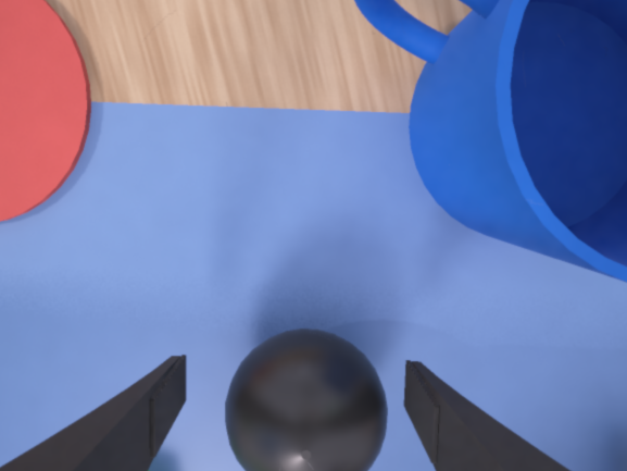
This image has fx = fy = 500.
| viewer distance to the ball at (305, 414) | 149 millimeters |
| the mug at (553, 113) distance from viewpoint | 189 millimeters |
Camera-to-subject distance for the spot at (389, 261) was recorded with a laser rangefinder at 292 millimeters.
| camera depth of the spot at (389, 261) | 292 millimeters |
